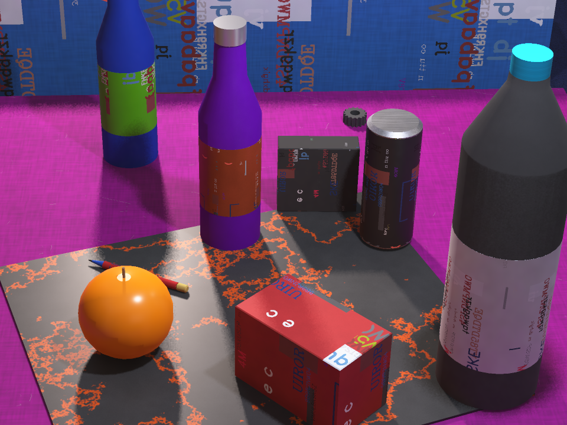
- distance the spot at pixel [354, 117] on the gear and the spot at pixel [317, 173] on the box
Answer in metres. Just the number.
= 0.192
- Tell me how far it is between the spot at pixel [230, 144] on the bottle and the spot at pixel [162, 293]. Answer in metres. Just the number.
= 0.171
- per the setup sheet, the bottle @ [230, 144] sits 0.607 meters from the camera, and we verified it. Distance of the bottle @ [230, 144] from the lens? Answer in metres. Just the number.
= 0.607
